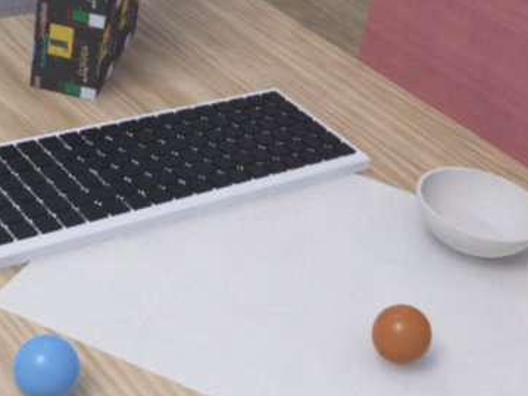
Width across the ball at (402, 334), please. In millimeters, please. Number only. 37
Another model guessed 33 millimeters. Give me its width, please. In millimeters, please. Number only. 37
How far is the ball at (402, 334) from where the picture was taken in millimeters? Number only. 718
